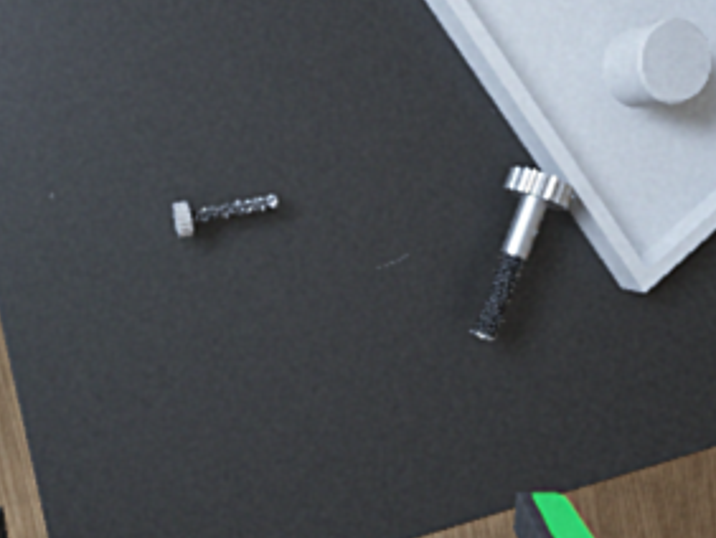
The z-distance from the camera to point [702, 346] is 0.42 m.
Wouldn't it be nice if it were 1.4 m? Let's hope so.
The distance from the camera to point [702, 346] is 0.42 m.
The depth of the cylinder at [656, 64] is 0.36 m.
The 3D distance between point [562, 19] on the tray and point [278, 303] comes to 0.19 m.
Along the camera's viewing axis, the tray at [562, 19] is 0.37 m out.
